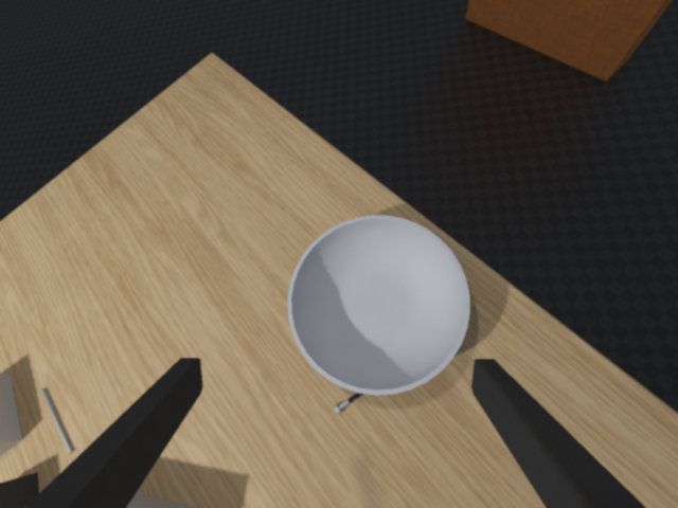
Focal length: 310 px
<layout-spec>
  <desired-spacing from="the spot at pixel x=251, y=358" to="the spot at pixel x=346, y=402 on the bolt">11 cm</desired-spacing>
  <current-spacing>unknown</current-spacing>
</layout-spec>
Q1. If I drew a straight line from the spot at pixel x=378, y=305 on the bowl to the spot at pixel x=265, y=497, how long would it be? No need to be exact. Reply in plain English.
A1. The vector from the spot at pixel x=378, y=305 on the bowl to the spot at pixel x=265, y=497 has a length of 17 cm.

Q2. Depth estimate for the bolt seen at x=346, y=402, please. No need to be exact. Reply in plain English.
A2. The range from the camera to the bolt seen at x=346, y=402 is 24 cm.

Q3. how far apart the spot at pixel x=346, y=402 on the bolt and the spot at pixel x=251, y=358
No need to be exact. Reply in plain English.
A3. The spot at pixel x=346, y=402 on the bolt and the spot at pixel x=251, y=358 are 9 cm apart.

